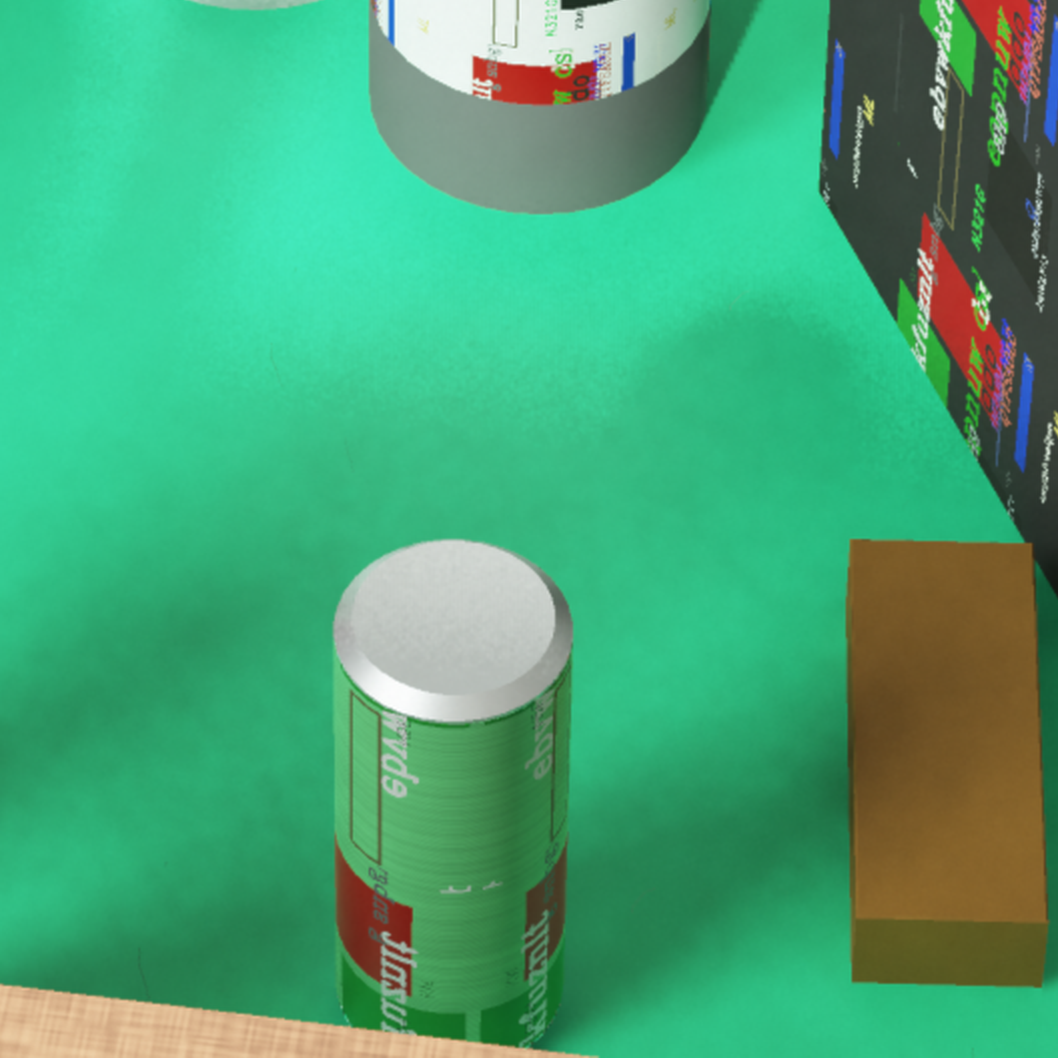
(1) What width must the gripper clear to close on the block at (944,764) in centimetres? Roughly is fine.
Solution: The span of the block at (944,764) from edge to edge is 5 cm.
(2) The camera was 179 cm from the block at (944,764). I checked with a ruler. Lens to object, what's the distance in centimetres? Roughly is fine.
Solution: The distance between the lens and the block at (944,764) is 179 cm.
